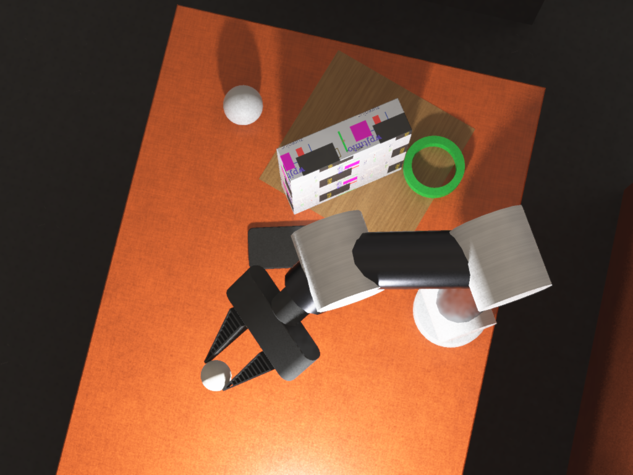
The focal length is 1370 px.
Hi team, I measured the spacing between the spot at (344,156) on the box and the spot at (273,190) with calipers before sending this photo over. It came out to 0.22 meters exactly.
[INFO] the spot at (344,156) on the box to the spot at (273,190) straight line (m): 0.22
